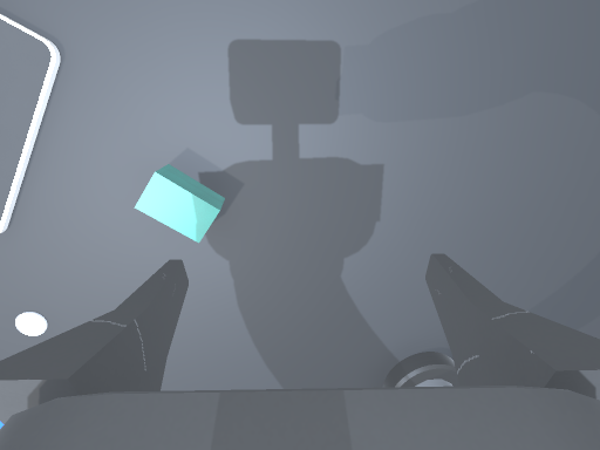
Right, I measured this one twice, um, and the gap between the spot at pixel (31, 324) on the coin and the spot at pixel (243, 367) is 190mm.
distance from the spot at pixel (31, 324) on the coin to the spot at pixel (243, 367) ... 190mm
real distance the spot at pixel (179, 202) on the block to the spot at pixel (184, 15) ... 125mm
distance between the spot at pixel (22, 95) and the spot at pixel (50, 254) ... 121mm
